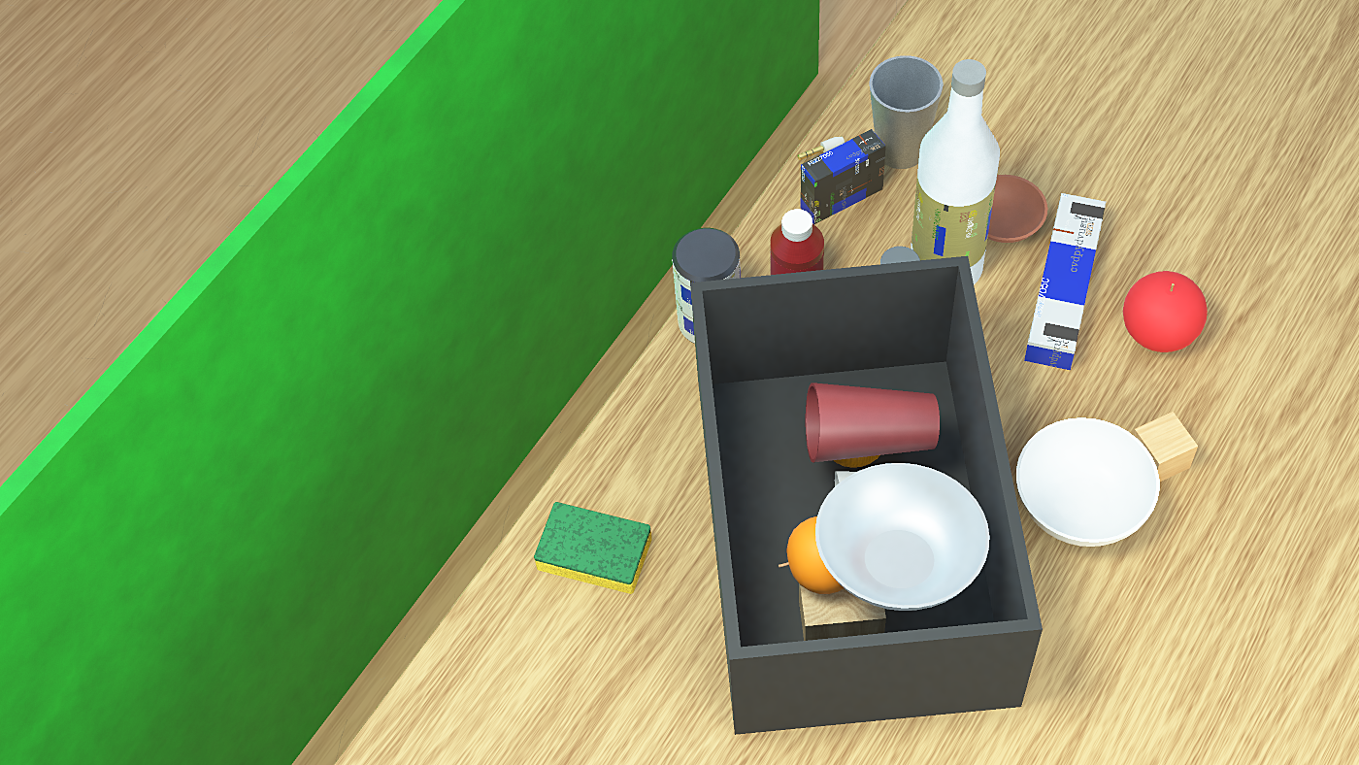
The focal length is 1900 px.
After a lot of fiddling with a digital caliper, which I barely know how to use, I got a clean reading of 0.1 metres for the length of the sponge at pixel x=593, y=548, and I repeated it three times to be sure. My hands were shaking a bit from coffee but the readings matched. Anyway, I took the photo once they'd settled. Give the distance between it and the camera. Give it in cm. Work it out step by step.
Actual size ≈ 10.0 cm (your figure)
Edge pixels: (541, 534), (644, 560)
Size in pixels = √((644 - 541)² + (560 - 534)²) = 106 px
Depth = focal length × actual size / size in pixels = 1900 × 10.0 / 106 = 179.2 cm
